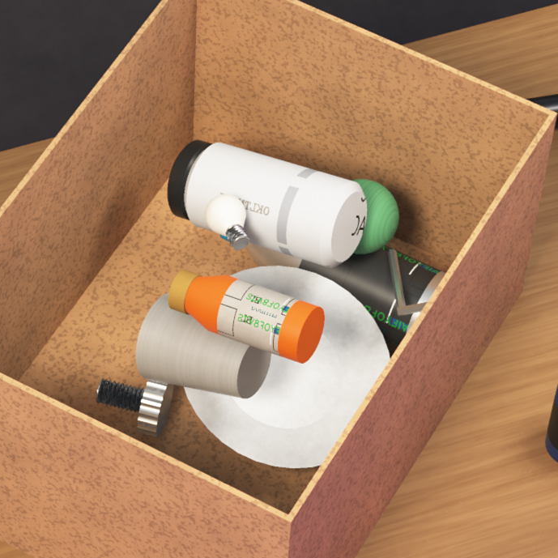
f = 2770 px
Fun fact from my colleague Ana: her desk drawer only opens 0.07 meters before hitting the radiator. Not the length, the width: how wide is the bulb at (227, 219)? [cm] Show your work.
Depth ~ 202.3 cm
Edges: (218, 233), (244, 207)
Apparent size = sqrt((244 - 218)**2 + (233 - 207)**2) = 37 px
True size = depth * apparent size / focal length = 202.3 * 37 / 2770 = 2.7 cm
